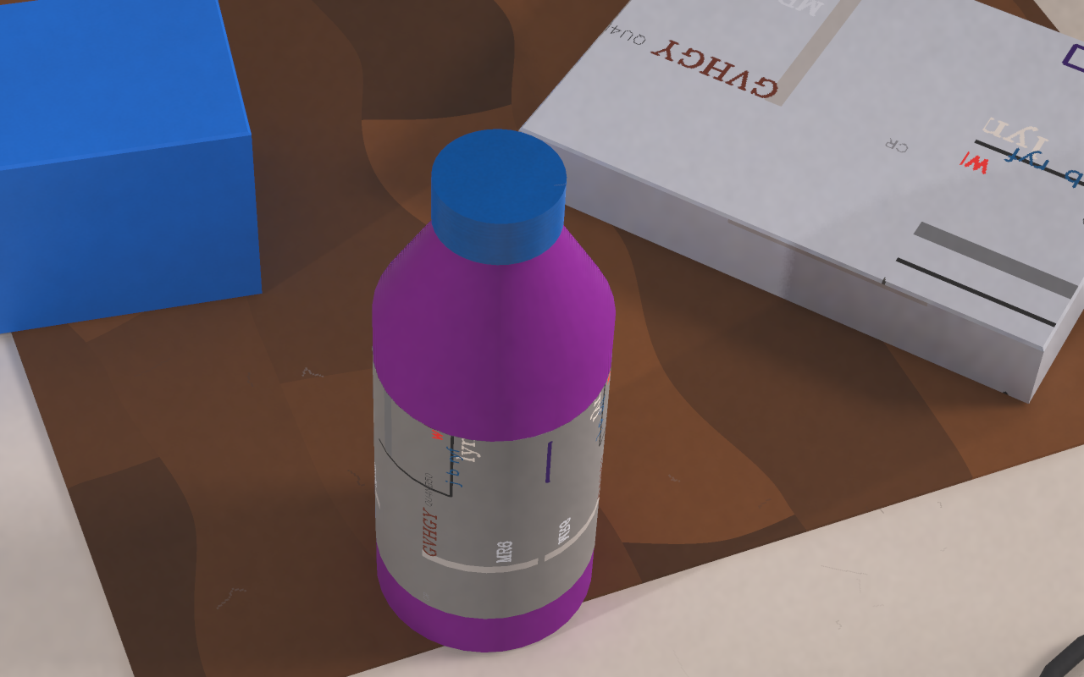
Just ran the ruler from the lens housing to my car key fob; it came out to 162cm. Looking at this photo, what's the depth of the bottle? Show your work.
True size ≈ 5.5 cm
Edges: (373, 391), (608, 389)
Apparent size = √((608 - 373)² + (391 - 389)²) = 235 px
Focal length ≈ 2450 px
Depth = focal length · true size / apparent size = 2450 · 5.5 / 235 = 57.3 cm
